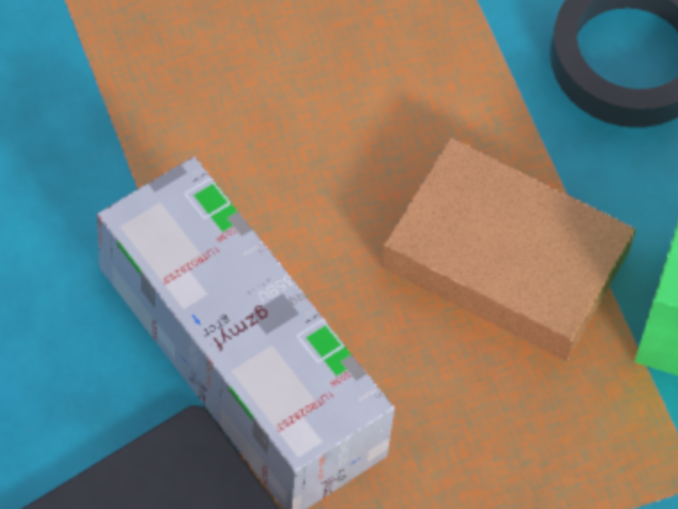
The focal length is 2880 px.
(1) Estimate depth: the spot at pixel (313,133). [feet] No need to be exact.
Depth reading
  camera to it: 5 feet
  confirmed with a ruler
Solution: 5
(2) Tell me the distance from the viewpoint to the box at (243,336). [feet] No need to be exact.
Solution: 5
